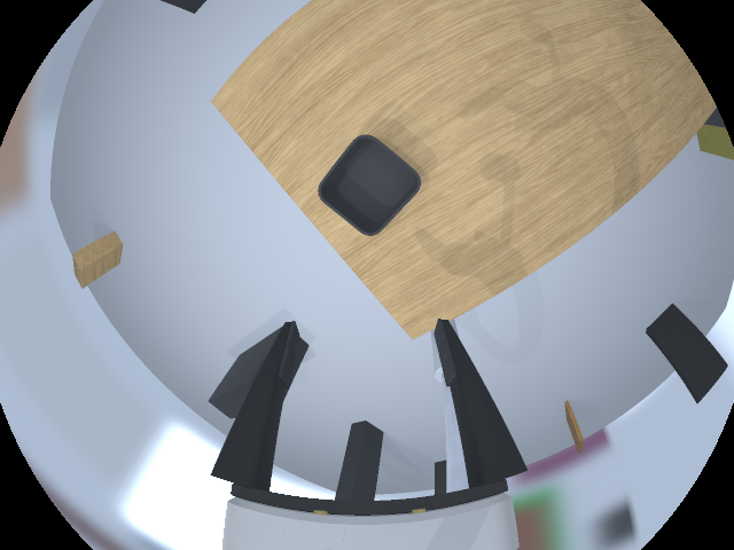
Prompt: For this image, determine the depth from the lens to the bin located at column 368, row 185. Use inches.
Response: 17 in

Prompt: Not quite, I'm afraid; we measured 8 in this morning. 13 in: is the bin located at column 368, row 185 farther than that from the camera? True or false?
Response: False

